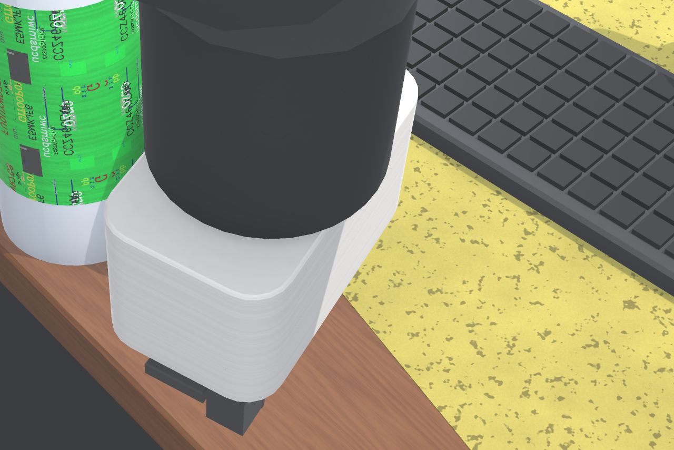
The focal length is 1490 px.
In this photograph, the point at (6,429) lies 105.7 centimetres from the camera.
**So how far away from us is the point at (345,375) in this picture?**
63.2 centimetres

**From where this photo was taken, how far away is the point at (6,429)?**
105.7 centimetres

